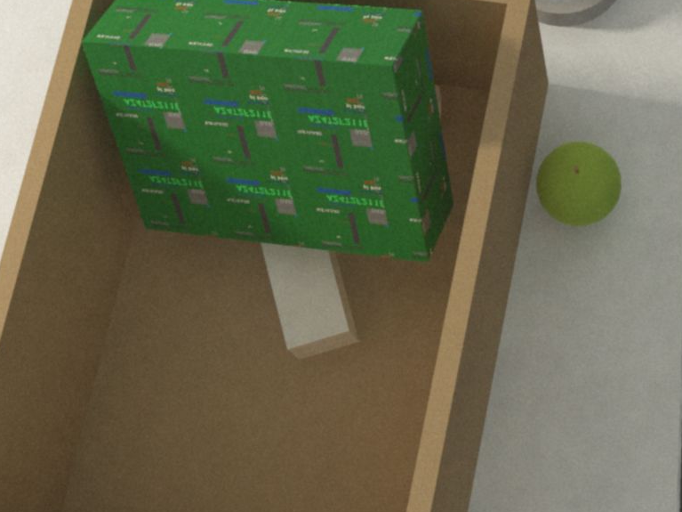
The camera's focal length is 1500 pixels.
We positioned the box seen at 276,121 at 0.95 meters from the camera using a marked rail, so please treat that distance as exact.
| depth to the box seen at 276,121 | 0.95 meters |
